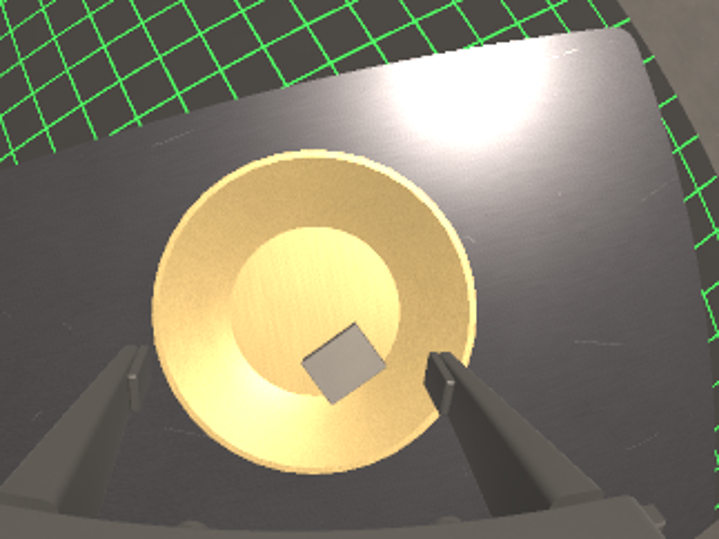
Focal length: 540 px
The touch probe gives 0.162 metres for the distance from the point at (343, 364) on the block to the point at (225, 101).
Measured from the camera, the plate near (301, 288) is 0.287 metres away.
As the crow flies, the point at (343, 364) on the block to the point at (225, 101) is 0.162 metres.
